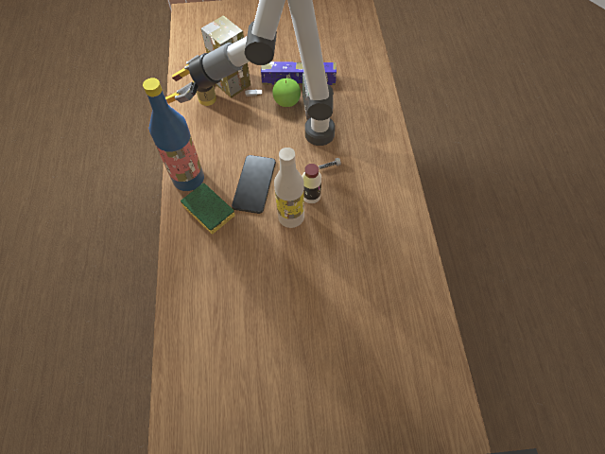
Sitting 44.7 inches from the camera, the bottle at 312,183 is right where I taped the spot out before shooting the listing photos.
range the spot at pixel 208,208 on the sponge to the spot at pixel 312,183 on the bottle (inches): 10.5
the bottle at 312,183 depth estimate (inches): 44.7
